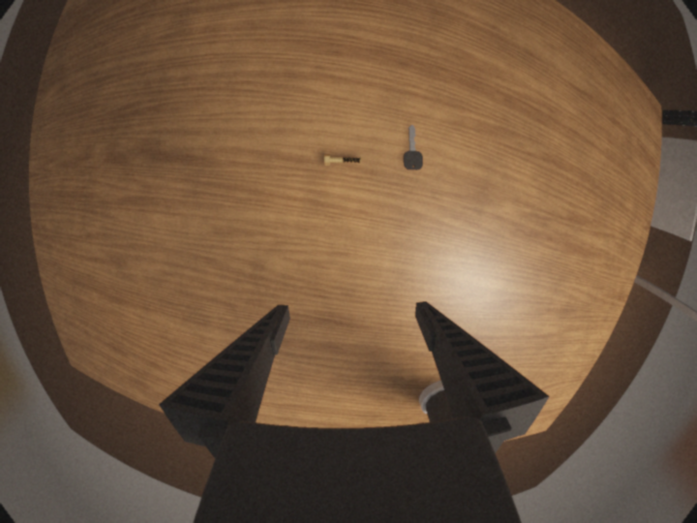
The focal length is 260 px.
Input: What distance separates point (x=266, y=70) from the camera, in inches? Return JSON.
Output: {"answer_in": 10.5}
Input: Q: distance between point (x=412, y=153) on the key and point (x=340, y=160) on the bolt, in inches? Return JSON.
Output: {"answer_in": 3.6}
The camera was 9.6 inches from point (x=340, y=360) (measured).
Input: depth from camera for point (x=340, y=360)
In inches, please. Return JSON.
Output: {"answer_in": 9.6}
